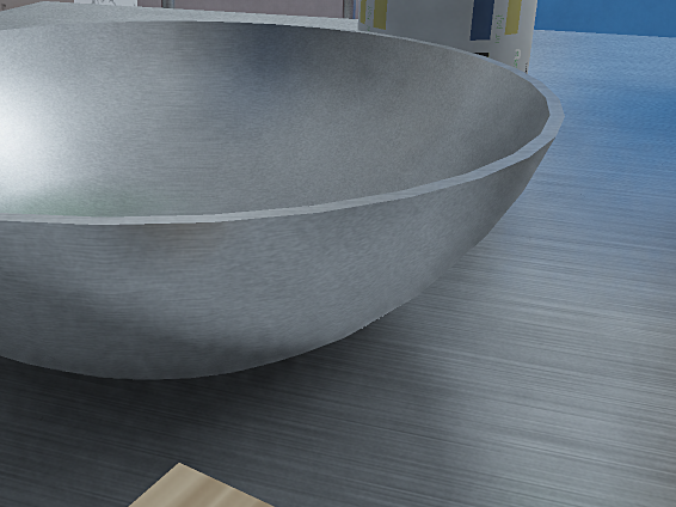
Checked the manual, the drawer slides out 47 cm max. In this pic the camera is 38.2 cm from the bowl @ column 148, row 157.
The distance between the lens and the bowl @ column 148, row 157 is 38.2 cm.
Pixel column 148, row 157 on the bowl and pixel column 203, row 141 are 2.7 cm apart.
